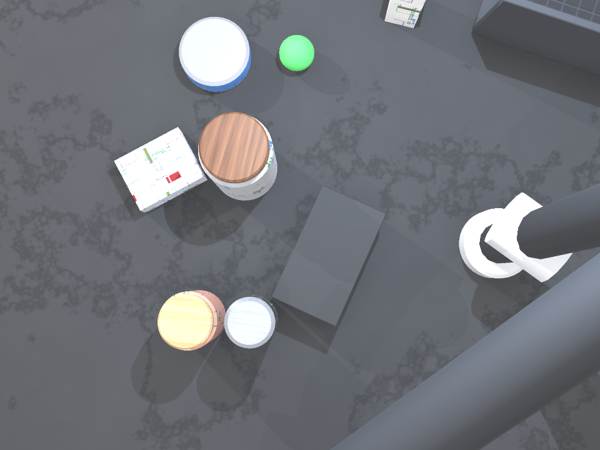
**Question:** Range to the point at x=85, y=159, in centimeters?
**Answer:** 90.4 cm

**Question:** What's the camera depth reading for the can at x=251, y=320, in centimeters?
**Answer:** 75.6 cm

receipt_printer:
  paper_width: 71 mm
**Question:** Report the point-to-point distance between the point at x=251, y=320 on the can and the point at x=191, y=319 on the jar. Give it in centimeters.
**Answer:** 6.7 cm

